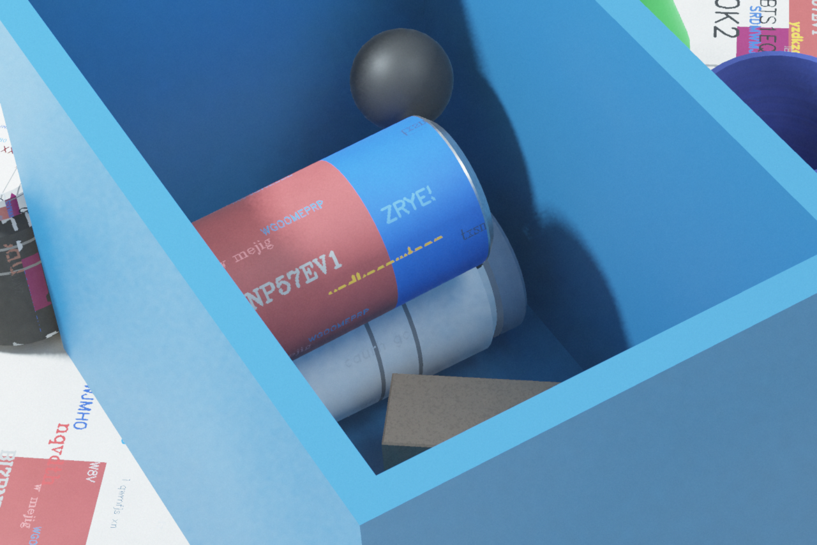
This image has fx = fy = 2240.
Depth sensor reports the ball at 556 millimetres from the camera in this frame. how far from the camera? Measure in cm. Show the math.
Depth: about 55.6 cm (your figure)
Answer: 55.6 cm
